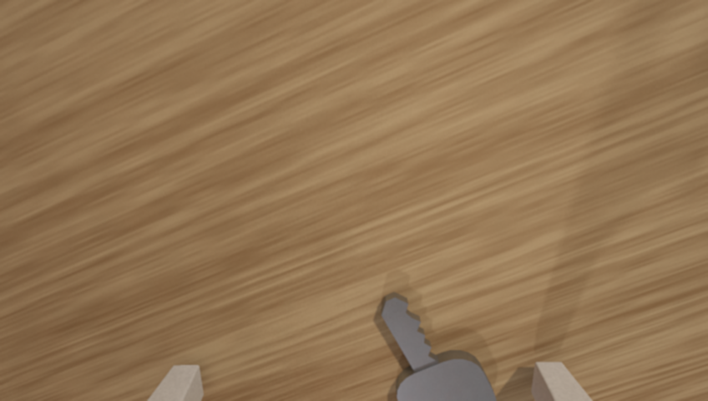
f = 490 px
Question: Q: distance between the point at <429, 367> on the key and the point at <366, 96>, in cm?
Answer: 6.7

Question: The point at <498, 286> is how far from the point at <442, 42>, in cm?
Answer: 5.7

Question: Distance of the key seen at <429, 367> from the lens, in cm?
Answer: 11.9

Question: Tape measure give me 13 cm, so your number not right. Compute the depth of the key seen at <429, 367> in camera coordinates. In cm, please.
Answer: 13

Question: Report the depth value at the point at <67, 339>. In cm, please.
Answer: 12.9

